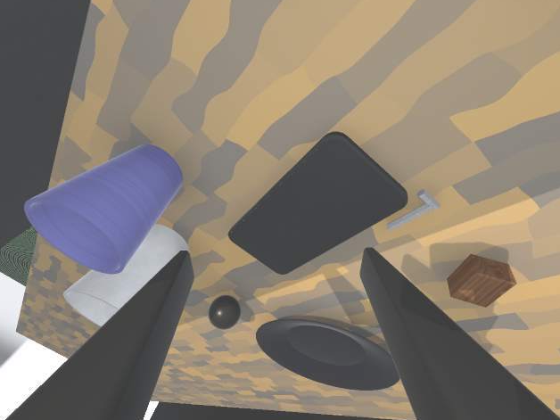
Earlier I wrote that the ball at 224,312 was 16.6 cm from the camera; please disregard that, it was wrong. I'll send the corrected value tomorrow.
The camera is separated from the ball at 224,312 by 33.5 cm.
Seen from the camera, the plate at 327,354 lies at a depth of 38.9 cm.
